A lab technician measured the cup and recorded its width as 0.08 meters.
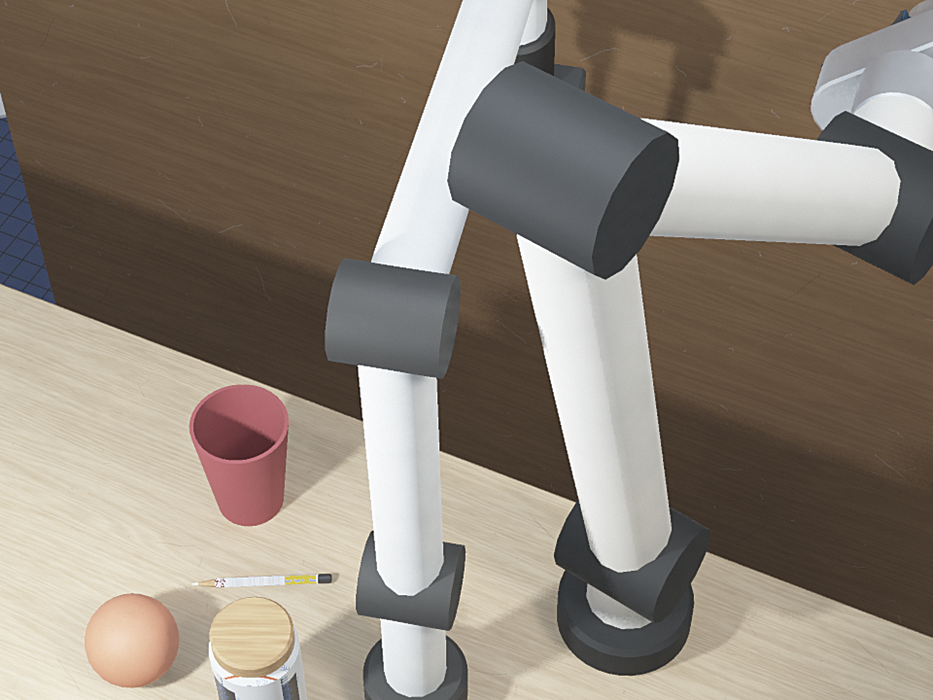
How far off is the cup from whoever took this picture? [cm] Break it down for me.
Actual span ≈ 8.0 cm (given)
Edges: (198, 455), (286, 455)
Apparent span = 286 - 198 = 88 px
Focal length ≈ 1890 px
Distance = focal length * actual span / apparent span = 1890 * 8.0 / 88 = 171.8 cm
